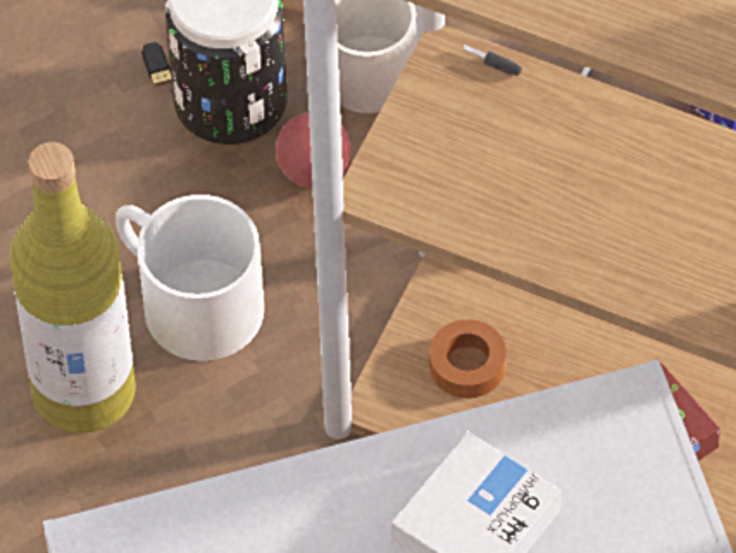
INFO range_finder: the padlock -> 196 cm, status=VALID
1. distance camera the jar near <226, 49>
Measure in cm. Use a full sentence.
The range from the camera to the jar near <226, 49> is 319 cm.
